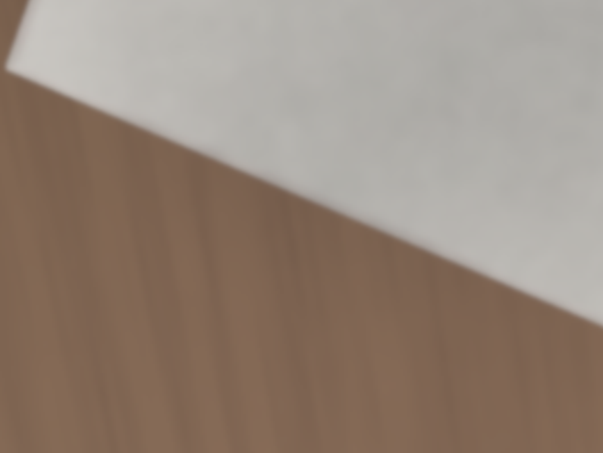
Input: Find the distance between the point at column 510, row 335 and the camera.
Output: 7.9 inches
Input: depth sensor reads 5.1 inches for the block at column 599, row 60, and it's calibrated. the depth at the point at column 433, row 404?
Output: 8.2 inches
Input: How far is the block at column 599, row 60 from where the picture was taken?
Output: 5.1 inches
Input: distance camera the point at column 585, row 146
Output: 5.2 inches
